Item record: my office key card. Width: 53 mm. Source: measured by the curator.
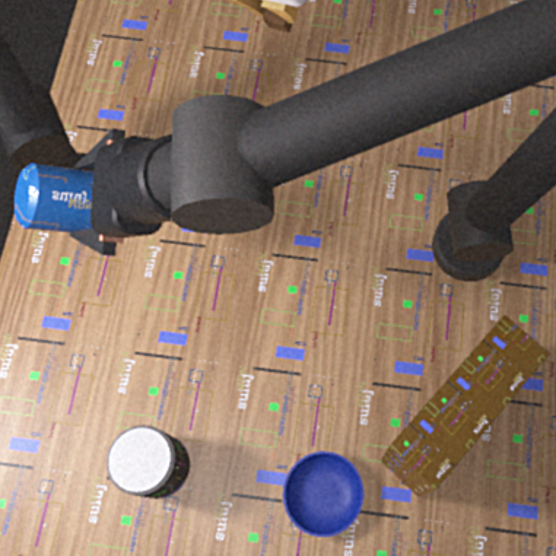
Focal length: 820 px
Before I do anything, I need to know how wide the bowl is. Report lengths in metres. 0.093 m.
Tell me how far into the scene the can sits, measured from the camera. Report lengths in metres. 0.892 m.
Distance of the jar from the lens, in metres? 0.817 m.
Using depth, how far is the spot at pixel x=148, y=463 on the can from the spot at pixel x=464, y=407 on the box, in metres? 0.349 m.
